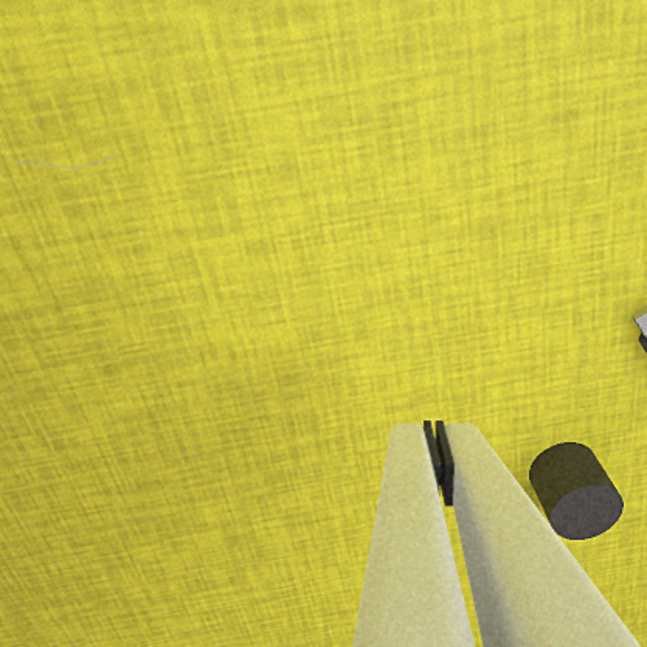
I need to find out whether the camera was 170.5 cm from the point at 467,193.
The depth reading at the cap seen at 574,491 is 24.6 cm.
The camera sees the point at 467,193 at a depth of 21.1 cm.
